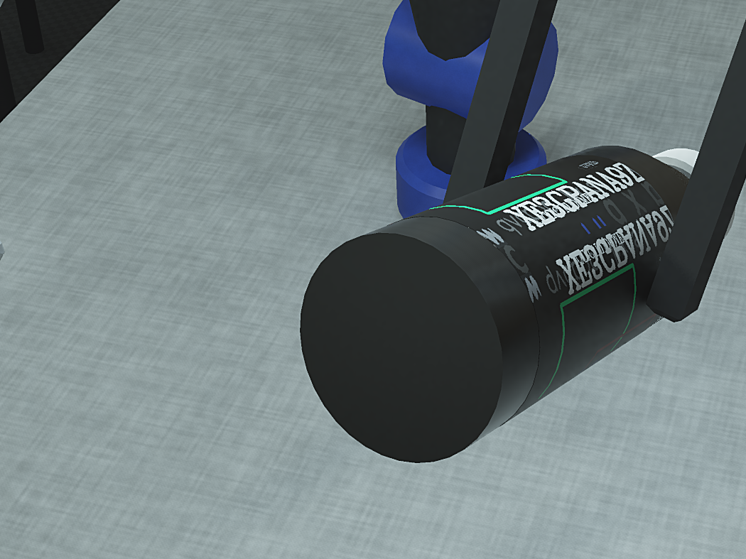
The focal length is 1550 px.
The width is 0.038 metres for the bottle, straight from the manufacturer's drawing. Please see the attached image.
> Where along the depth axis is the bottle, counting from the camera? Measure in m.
0.246 metres.
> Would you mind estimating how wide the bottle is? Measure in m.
0.038 metres.
